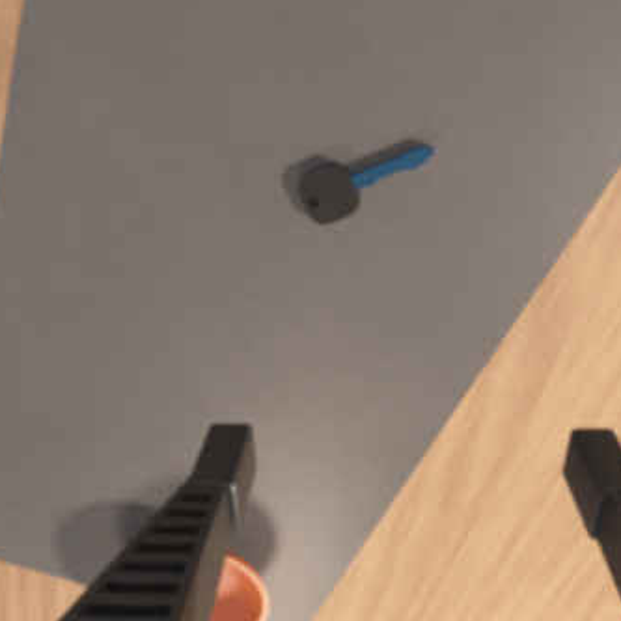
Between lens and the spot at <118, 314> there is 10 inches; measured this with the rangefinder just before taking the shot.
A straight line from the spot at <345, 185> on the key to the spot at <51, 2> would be 5 inches long.
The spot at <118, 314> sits 10 inches from the camera.
